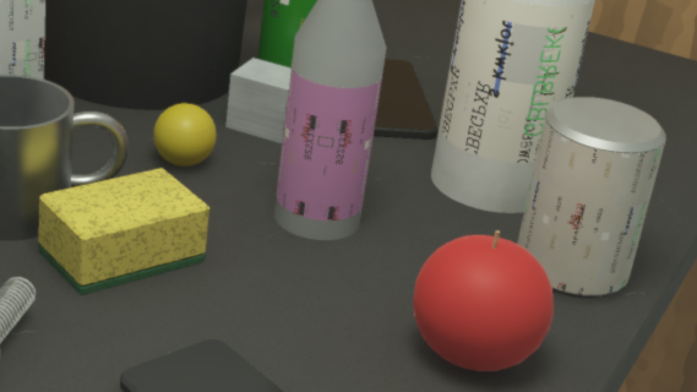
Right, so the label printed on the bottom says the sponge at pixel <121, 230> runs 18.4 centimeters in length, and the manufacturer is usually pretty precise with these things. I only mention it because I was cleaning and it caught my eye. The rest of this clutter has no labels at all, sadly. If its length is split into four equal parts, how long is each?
4.6 centimeters
